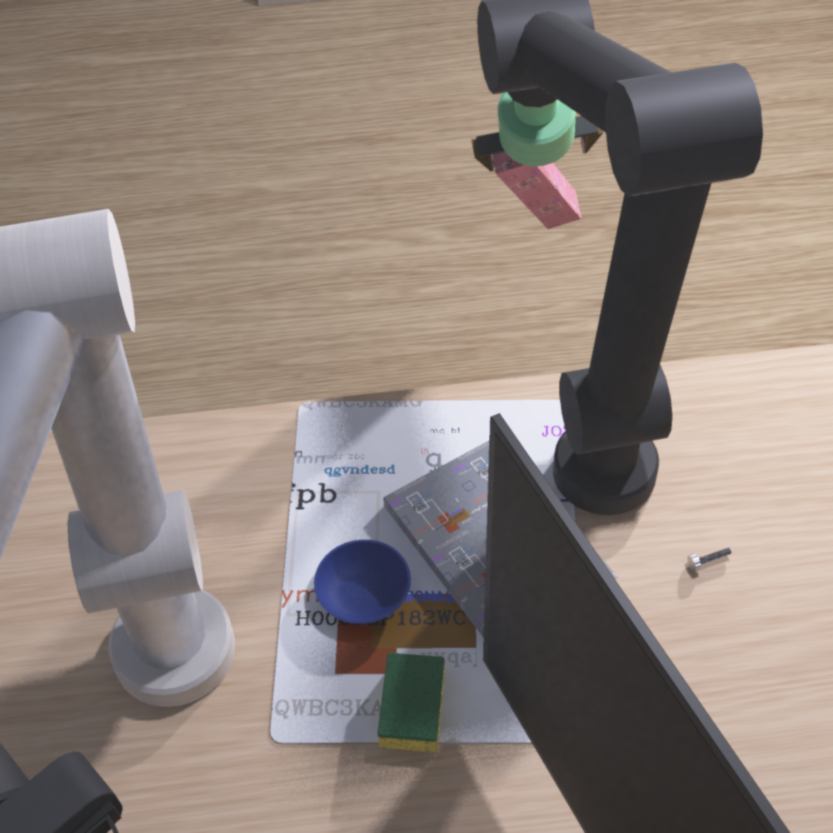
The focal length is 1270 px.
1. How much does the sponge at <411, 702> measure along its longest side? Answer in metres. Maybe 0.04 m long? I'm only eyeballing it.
The longest visible dimension of the sponge at <411, 702> is 0.09 m.
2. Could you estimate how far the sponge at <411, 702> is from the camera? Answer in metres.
Measured from the camera, the sponge at <411, 702> is 1.22 m away.
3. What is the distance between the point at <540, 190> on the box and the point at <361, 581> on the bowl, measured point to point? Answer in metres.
The 3D distance between the point at <540, 190> on the box and the point at <361, 581> on the bowl comes to 0.52 m.
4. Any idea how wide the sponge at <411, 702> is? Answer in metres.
In reality, the sponge at <411, 702> is 0.06 m wide.
